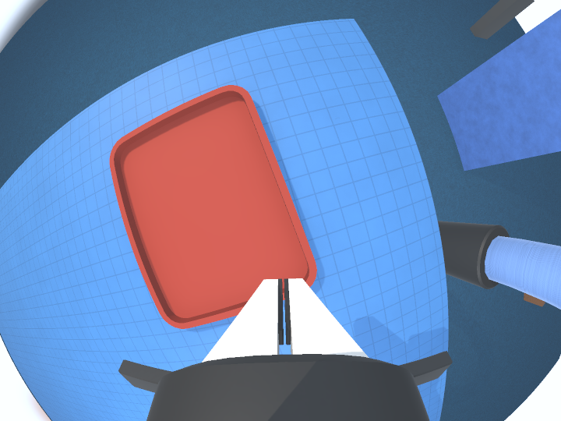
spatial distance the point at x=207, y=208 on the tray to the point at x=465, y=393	2775 millimetres
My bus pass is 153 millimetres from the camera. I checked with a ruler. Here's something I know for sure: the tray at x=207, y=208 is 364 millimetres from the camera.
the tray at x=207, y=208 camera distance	364 millimetres
